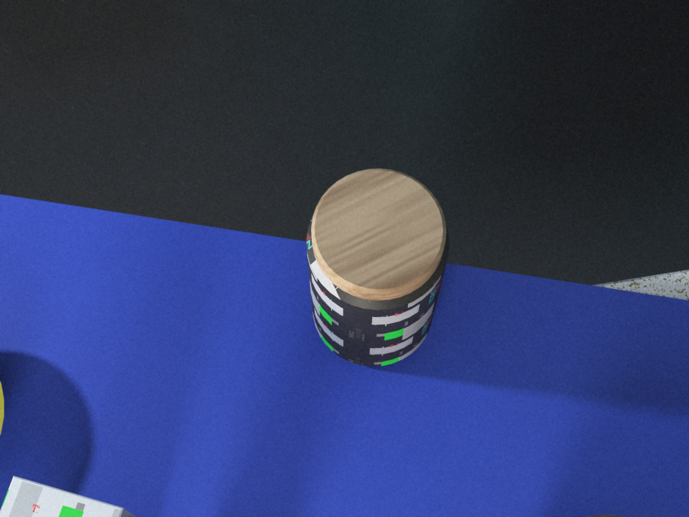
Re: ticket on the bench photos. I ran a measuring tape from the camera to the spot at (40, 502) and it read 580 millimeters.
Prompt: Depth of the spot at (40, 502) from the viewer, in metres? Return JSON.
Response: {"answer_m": 0.58}

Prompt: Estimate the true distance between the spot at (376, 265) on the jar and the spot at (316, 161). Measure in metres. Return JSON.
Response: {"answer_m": 1.012}

